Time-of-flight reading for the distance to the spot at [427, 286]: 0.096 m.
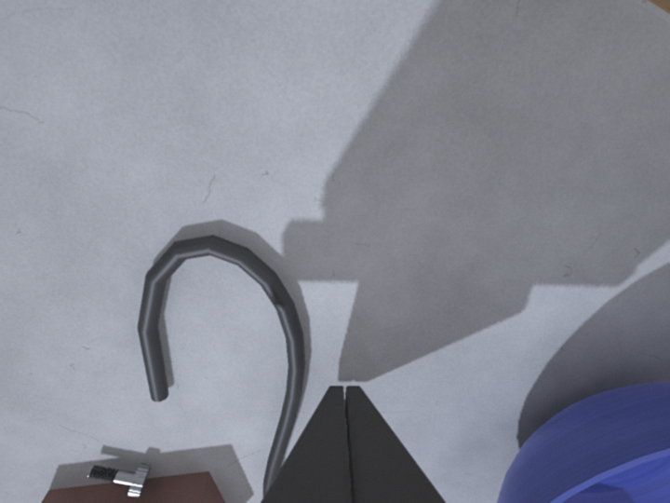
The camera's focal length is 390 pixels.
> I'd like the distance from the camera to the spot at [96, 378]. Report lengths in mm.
109
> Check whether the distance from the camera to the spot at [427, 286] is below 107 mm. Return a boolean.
true
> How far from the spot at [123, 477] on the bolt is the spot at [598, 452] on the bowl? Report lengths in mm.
132
